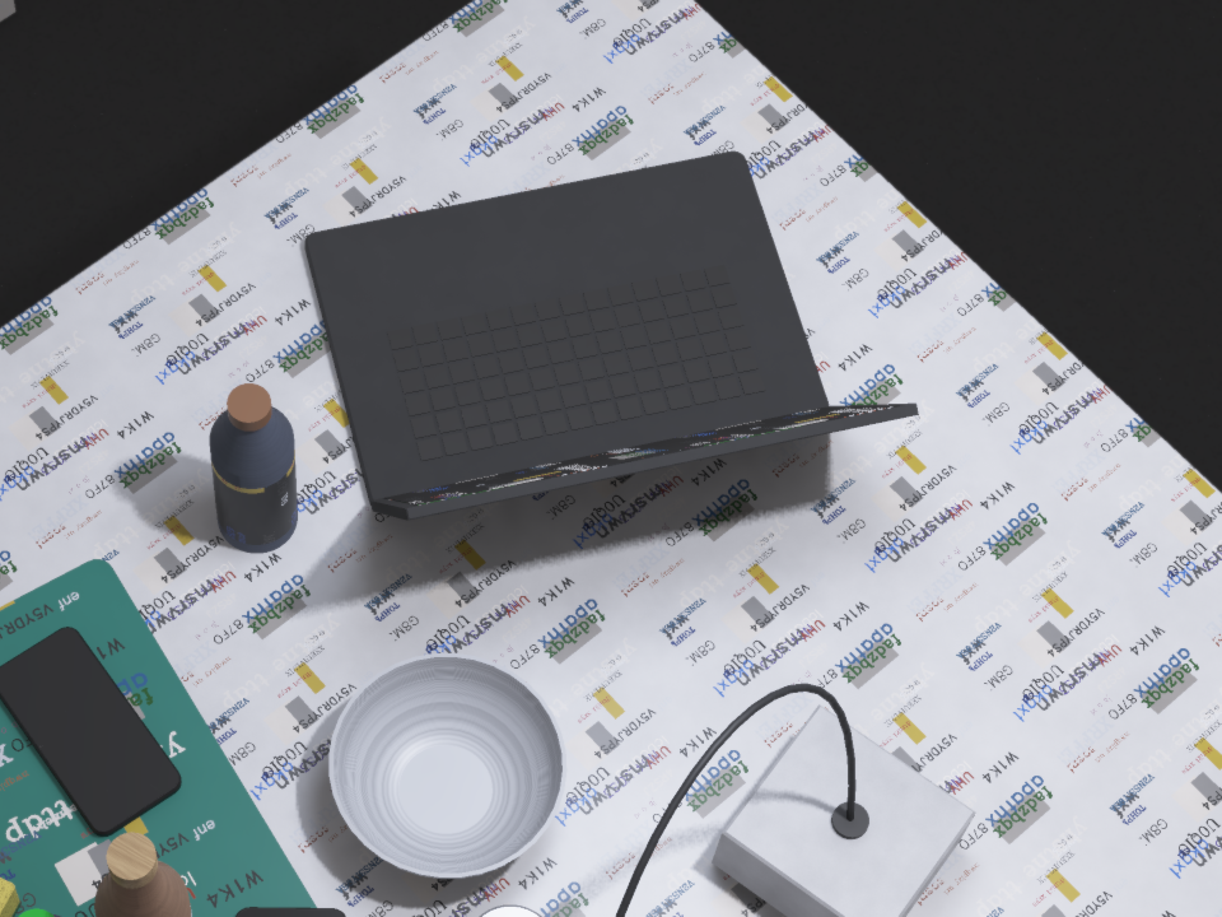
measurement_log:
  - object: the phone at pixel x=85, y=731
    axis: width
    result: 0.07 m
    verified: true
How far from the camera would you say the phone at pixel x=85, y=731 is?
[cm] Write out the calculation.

Real size = 7.0 cm (given)
Edges: (44, 759), (127, 701)
Size in pixels = sqrt((127 - 44)^2 + (759 - 701)^2) = 101 px
Focal length: about 2840 px
Depth = focal length * real size / size in pixels = 2840 * 7.0 / 101 = 196.8 cm
